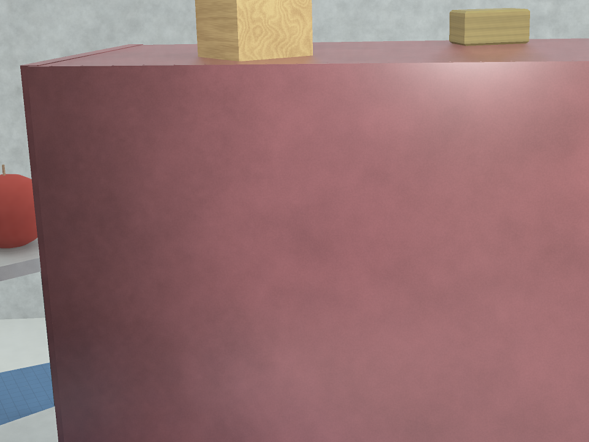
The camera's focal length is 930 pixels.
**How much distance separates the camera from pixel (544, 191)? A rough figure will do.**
52 cm

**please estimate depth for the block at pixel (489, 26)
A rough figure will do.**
62 cm

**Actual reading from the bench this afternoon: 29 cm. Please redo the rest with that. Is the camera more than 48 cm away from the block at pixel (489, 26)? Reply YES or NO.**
NO

